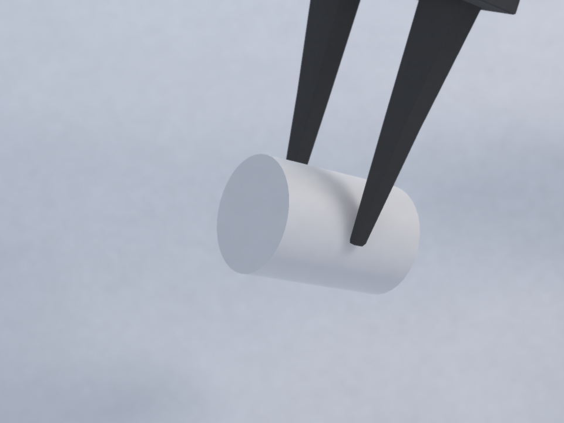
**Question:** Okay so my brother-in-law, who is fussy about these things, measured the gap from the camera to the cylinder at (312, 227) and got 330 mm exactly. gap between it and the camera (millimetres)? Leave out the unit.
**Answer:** 330

